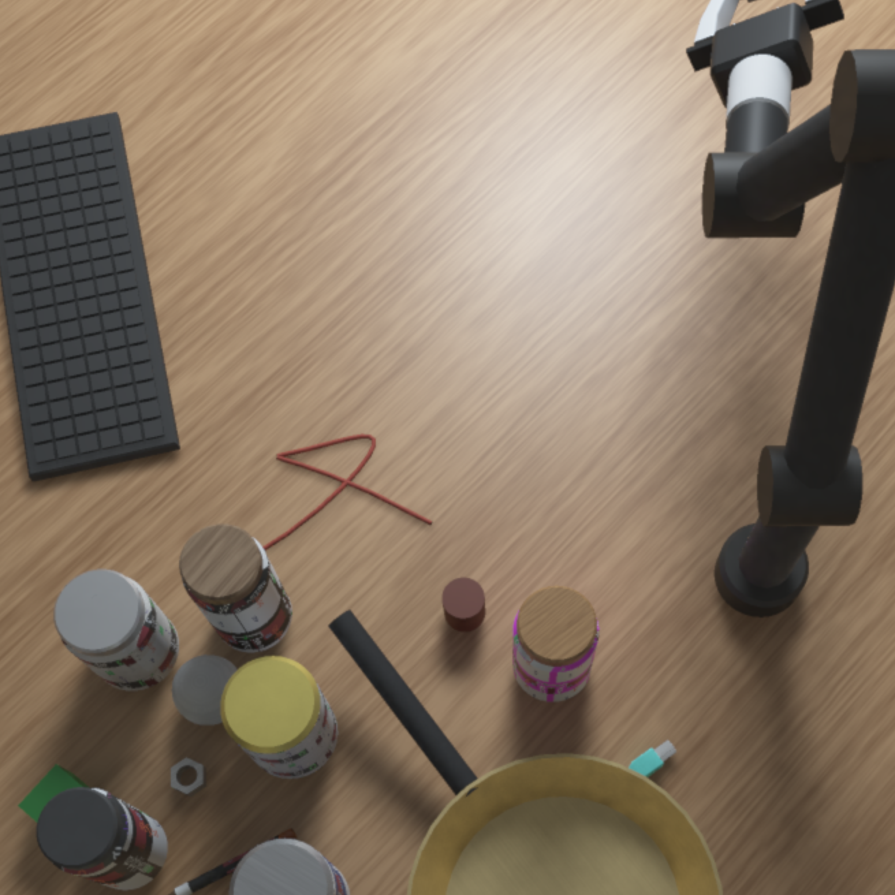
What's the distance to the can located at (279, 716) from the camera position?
Estimated at 937 mm.
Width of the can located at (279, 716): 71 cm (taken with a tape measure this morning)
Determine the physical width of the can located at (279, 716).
71 cm can't be right. It looks like about 71 mm.
